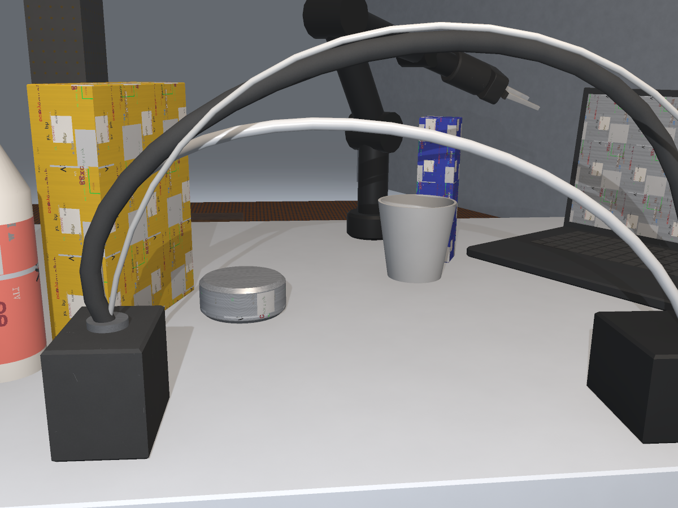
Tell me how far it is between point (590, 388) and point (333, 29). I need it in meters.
0.543

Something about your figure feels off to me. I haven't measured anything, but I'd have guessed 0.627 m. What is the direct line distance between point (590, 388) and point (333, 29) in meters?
0.543

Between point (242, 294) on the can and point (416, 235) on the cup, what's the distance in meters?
0.22

